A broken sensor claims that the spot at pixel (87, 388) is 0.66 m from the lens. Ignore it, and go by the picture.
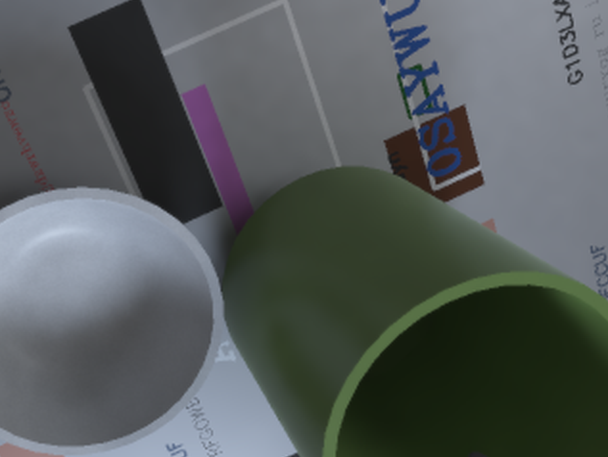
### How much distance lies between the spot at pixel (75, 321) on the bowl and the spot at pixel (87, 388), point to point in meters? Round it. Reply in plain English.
Estimated: 0.02 m.

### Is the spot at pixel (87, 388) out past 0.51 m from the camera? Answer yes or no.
no

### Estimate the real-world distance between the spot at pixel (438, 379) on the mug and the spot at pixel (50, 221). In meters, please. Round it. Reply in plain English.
The distance is about 0.13 m.

